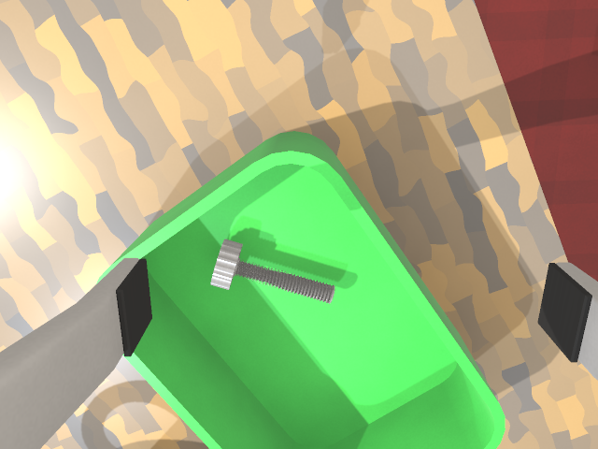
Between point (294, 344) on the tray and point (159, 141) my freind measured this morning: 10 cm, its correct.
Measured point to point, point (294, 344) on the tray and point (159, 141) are 10 cm apart.
